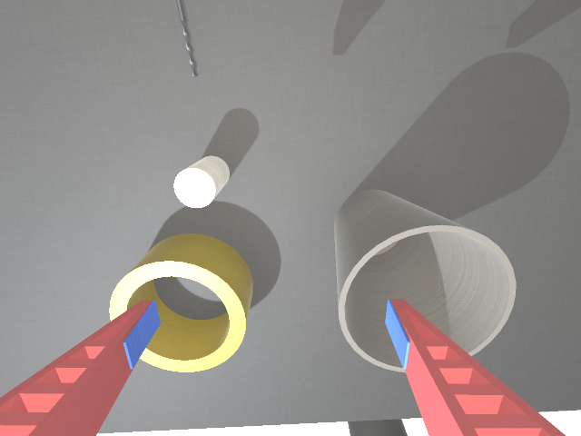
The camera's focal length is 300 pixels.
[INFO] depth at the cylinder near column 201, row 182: 187 mm.
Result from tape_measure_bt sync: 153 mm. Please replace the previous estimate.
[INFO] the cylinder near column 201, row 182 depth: 153 mm.
